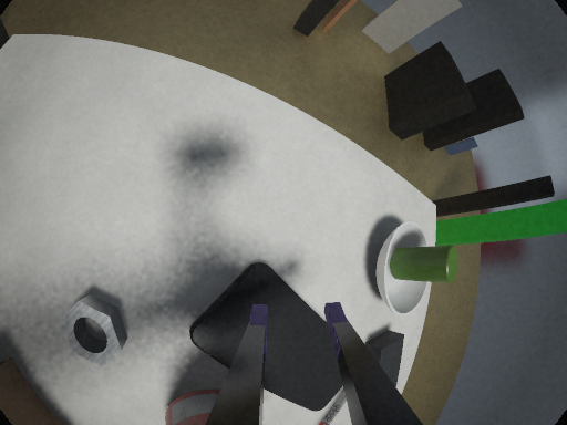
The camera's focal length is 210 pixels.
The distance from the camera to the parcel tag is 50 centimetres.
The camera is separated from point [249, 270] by 14 centimetres.
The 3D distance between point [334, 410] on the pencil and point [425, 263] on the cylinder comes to 18 centimetres.
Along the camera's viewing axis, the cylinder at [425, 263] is 17 centimetres out.
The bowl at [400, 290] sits 21 centimetres from the camera.
